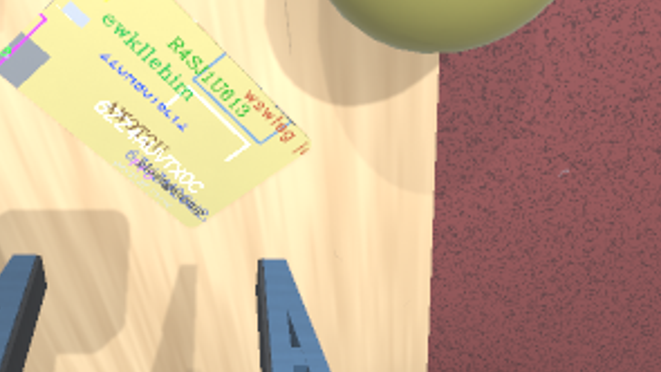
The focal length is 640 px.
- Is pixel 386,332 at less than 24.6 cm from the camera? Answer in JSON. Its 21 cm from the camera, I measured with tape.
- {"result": true}
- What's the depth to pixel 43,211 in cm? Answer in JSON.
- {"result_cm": 16.2}
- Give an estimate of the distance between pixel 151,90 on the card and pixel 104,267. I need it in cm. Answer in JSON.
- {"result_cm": 6.2}
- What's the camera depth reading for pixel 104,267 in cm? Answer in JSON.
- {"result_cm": 17.8}
